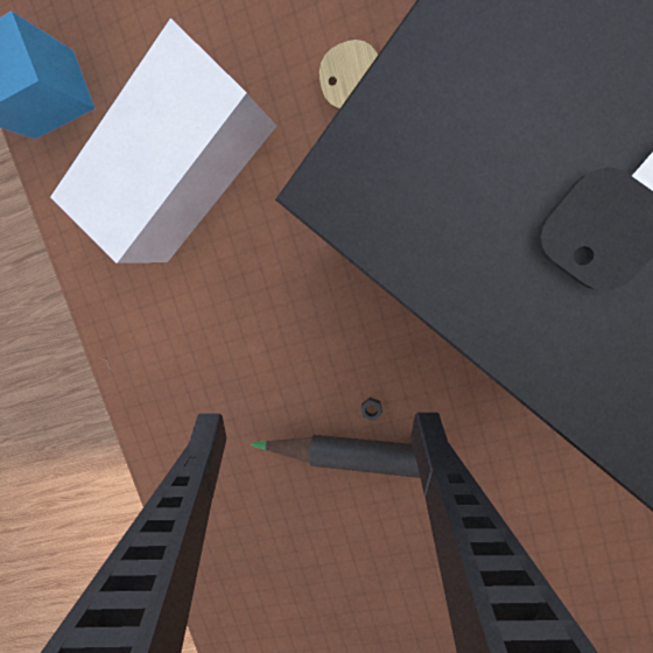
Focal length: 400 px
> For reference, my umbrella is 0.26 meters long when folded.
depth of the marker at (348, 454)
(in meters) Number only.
0.2
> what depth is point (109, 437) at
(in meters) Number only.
1.27
